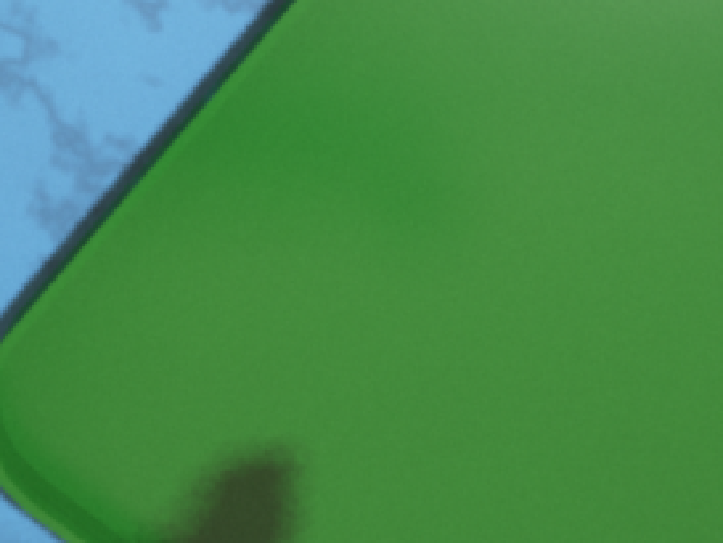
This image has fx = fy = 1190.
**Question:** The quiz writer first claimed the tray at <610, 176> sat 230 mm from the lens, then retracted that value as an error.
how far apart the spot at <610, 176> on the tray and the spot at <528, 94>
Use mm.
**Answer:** 22 mm.

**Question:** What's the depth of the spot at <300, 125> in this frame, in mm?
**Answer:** 219 mm.

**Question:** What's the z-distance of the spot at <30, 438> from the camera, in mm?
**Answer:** 232 mm.

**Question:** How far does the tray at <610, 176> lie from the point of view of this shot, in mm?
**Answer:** 228 mm.

